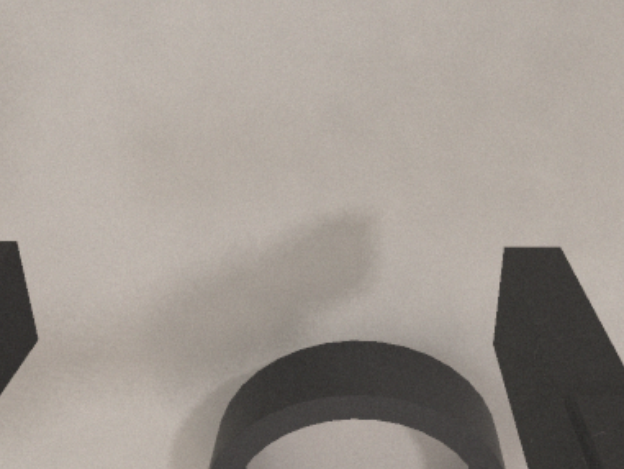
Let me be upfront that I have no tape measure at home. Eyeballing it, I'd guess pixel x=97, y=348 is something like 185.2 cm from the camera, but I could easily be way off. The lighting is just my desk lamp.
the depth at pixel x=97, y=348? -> Pixel x=97, y=348 has a depth from the camera of 22.1 cm.
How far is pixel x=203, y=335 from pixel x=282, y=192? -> The vector from pixel x=203, y=335 to pixel x=282, y=192 has a length of 5.4 cm.
